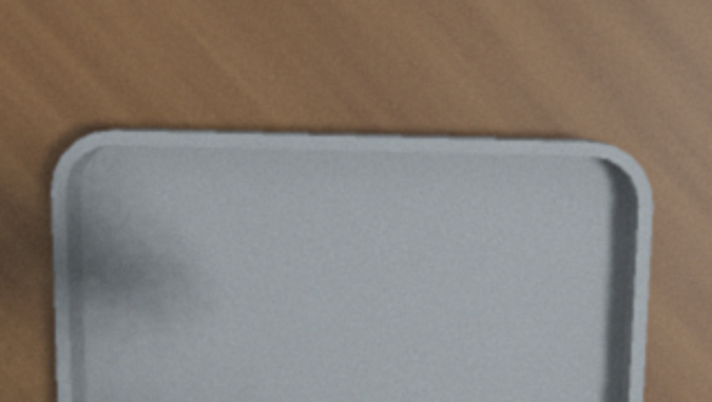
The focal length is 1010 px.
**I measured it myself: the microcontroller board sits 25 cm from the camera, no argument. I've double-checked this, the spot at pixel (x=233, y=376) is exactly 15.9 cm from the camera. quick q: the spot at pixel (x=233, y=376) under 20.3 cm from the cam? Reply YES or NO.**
YES

